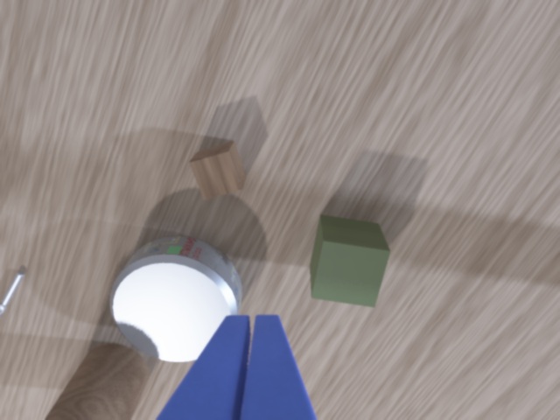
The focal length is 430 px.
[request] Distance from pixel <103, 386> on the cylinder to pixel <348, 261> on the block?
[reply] 191 mm
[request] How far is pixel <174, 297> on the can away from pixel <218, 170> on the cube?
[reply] 88 mm
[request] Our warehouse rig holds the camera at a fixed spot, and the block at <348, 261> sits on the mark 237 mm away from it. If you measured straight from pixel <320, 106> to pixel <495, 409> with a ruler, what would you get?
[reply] 260 mm
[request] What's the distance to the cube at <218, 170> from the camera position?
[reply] 234 mm
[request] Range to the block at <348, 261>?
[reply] 237 mm
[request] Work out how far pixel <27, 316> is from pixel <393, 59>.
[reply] 294 mm
